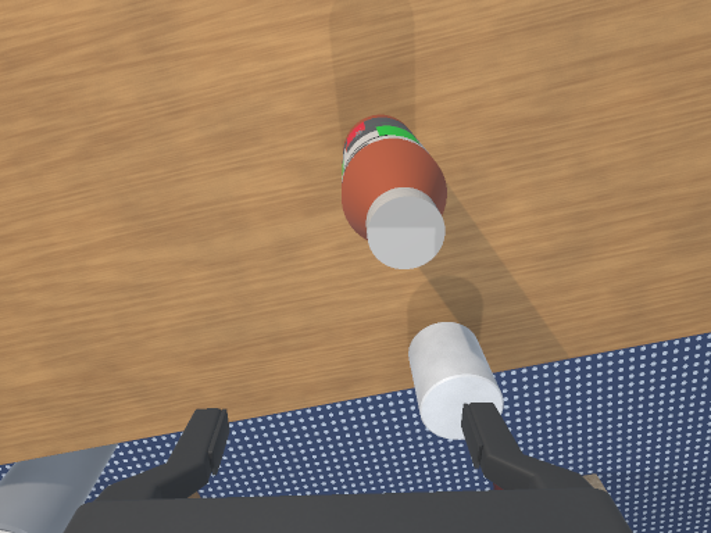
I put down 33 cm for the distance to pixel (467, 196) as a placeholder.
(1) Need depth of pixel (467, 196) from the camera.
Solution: I'd say 34 cm.
